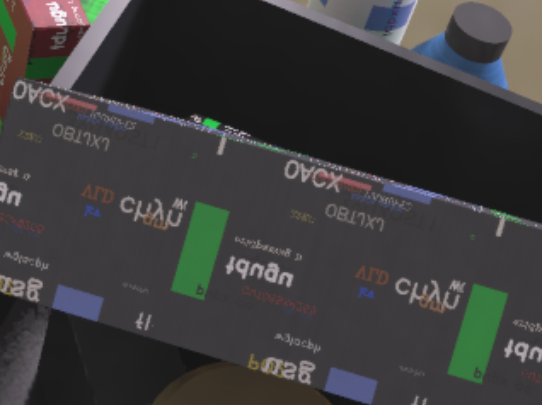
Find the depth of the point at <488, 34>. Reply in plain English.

Looks like 666 mm.

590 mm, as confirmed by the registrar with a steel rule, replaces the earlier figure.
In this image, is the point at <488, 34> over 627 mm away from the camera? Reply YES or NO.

NO

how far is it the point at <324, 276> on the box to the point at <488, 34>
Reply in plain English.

I get 249 mm.

